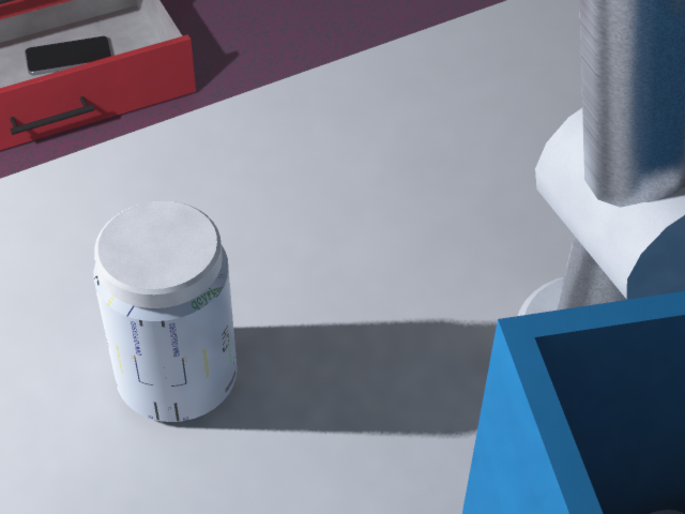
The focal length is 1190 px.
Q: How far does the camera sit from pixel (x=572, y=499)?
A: Estimated at 407 millimetres.
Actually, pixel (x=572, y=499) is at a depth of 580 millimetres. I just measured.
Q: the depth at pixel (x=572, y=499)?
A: 580 millimetres.
